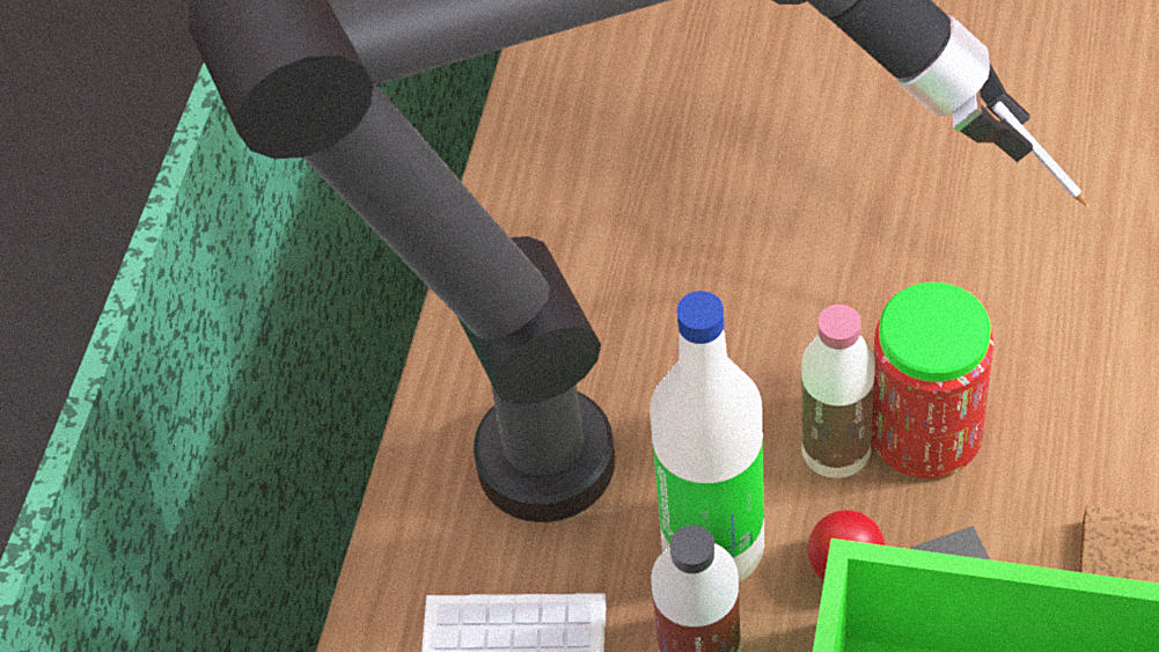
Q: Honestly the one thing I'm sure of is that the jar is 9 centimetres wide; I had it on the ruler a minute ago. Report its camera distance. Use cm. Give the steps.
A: Physical size ≈ 9.0 cm (given)
Edge pixels: (874, 379), (988, 381)
Size in pixels = √((988 - 874)² + (381 - 379)²) = 114 px
Focal length ≈ 2340 px
Depth = focal length × physical size / size in pixels = 2340 × 9.0 / 114 = 184.7 cm
